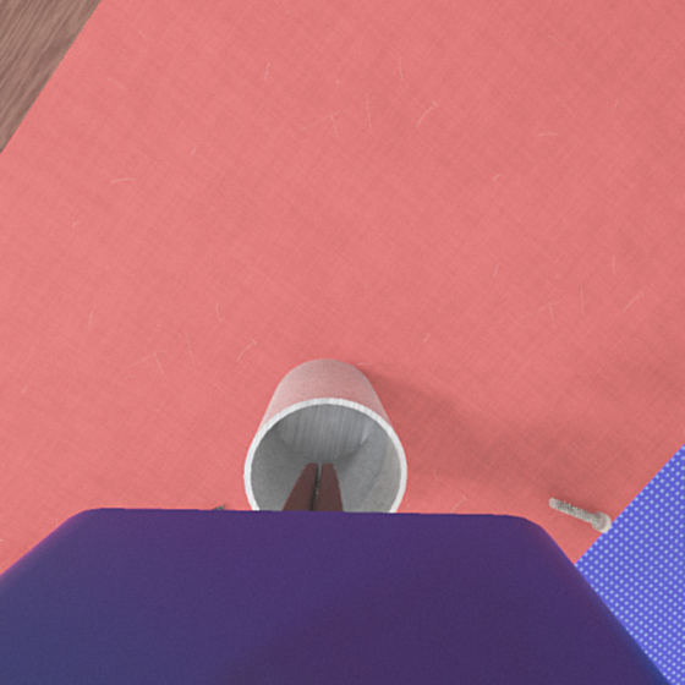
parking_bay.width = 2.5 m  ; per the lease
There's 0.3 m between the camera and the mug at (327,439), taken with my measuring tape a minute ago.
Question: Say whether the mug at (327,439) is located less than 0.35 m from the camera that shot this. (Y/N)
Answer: Y.

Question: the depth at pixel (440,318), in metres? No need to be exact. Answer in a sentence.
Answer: It's 0.29 m away.

